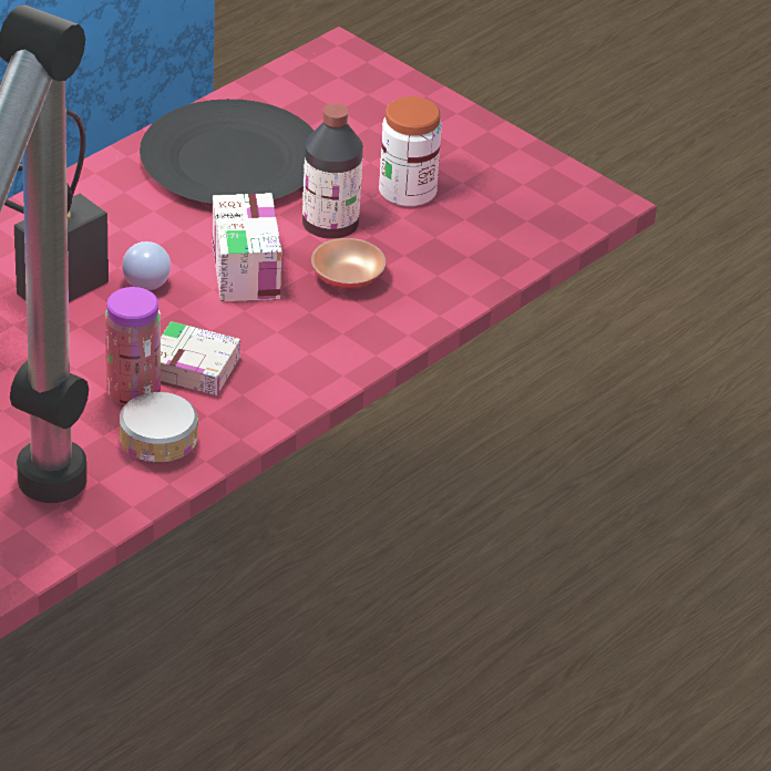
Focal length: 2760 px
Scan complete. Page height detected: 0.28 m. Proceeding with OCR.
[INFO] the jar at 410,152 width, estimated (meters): 0.07
